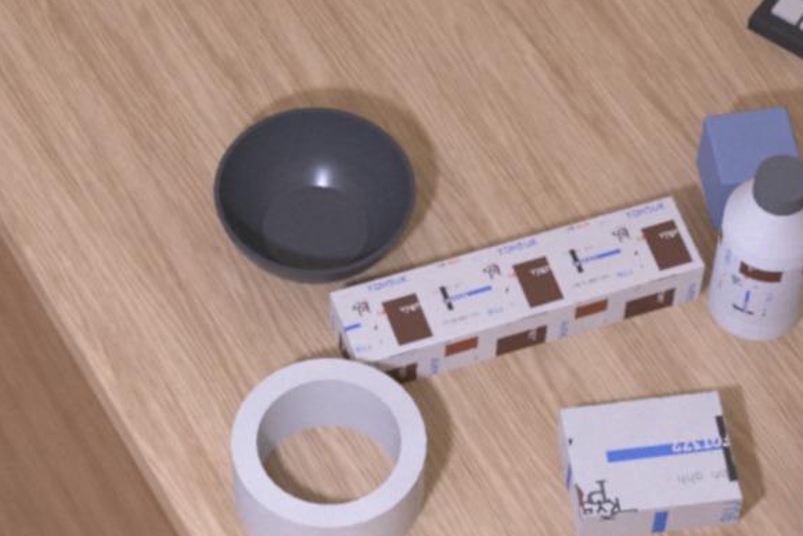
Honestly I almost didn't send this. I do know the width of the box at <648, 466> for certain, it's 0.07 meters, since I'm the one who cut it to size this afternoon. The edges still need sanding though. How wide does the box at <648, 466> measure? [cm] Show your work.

True size = 7.0 cm, as given
No estimate is needed, so the answer is 7.0 cm.
